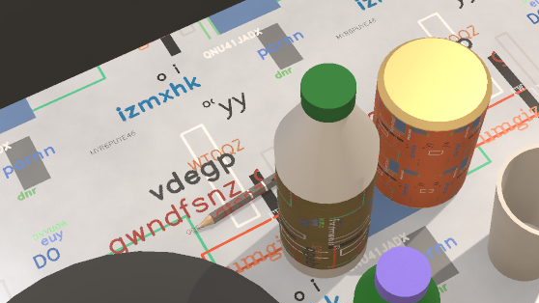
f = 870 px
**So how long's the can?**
about 0.124 m

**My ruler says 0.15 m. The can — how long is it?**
0.15 m

